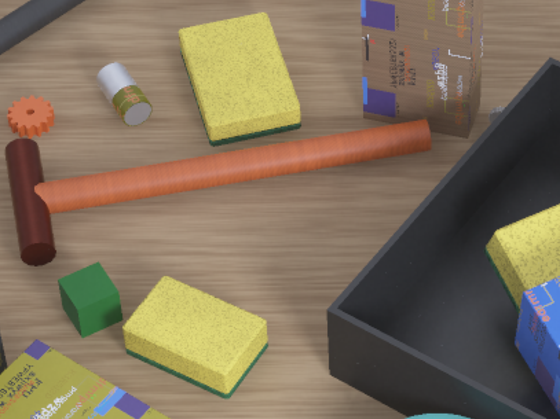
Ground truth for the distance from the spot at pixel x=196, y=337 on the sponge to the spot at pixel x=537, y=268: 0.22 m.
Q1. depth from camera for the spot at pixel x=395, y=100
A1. 1.62 m

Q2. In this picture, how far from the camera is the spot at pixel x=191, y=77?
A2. 1.65 m

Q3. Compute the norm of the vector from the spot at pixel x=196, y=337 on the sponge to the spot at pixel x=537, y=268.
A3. 0.22 m

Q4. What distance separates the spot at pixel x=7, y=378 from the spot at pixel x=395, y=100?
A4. 0.35 m

